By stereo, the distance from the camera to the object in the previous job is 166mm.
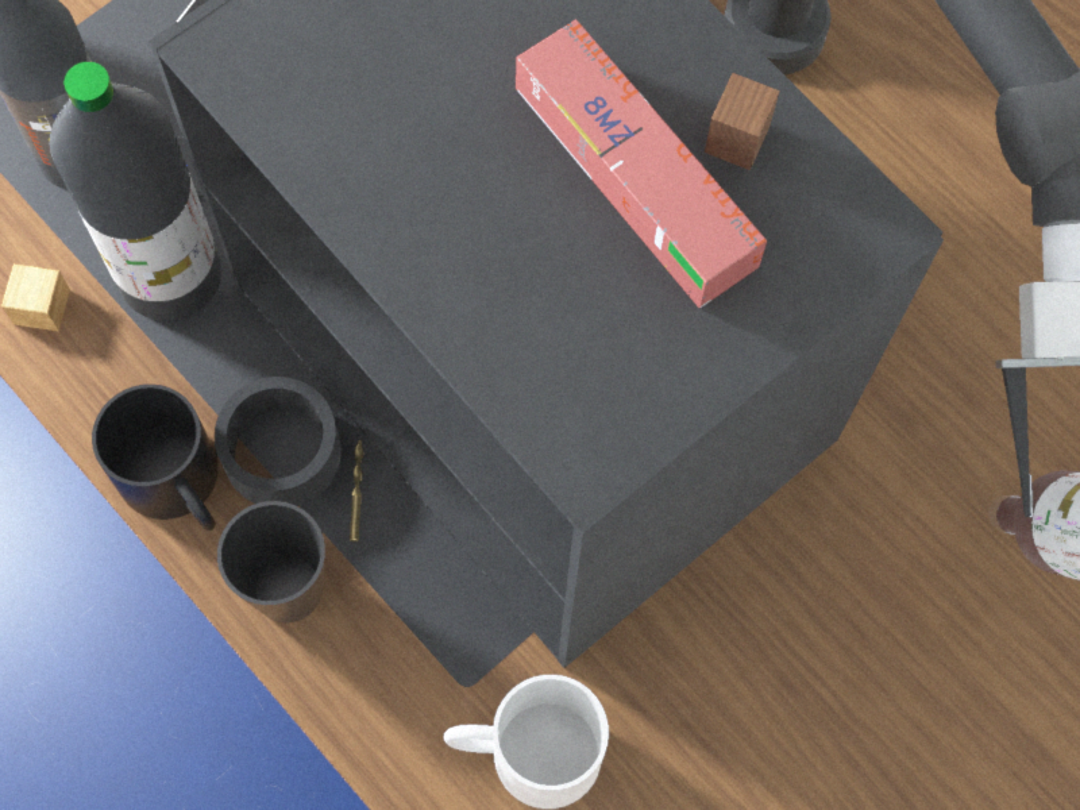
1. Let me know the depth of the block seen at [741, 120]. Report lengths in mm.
1071 millimeters
